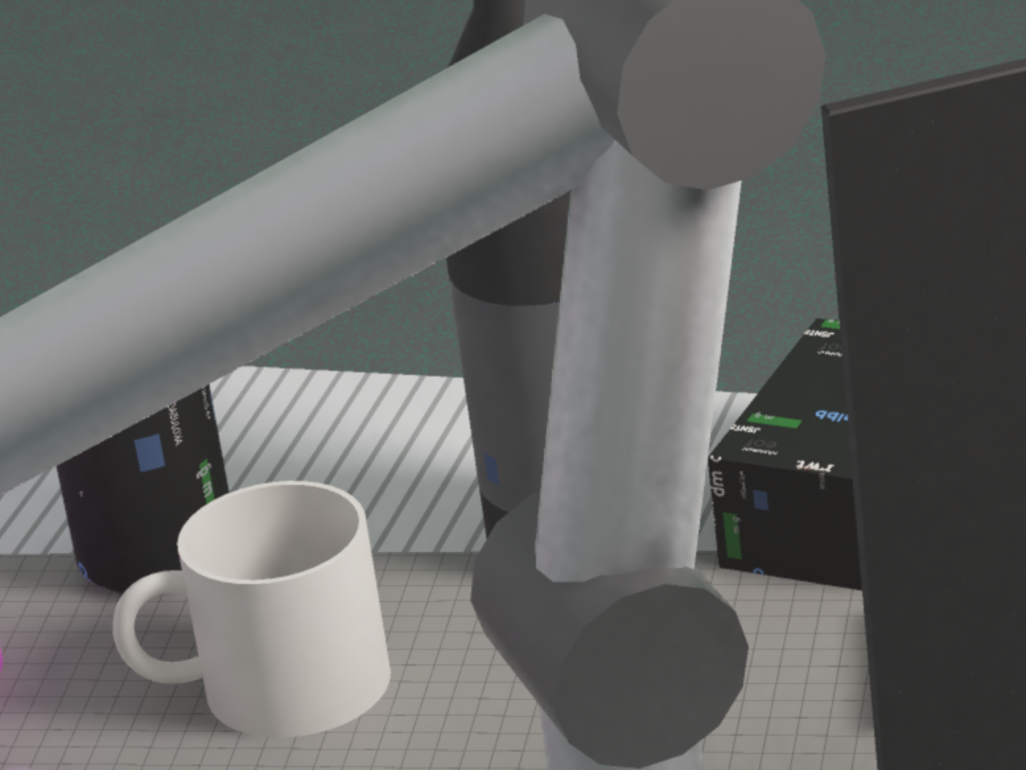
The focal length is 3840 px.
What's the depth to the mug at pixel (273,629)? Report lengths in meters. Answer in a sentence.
The camera sees the mug at pixel (273,629) at a depth of 1.72 meters.
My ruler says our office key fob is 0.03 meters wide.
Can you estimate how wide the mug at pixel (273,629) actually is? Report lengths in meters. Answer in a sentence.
The true width of the mug at pixel (273,629) is 0.12 meters.
